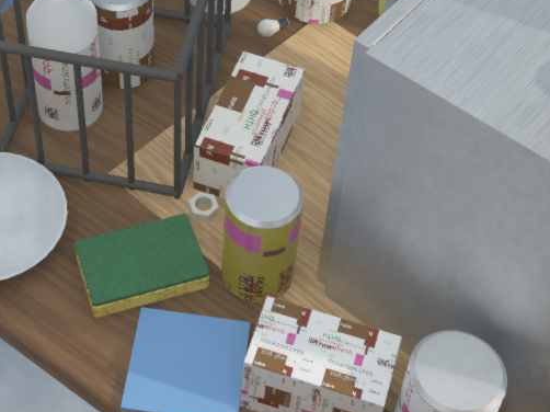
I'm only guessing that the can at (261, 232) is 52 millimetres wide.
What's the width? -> 63 millimetres
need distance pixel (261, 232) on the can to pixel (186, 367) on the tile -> 140 millimetres
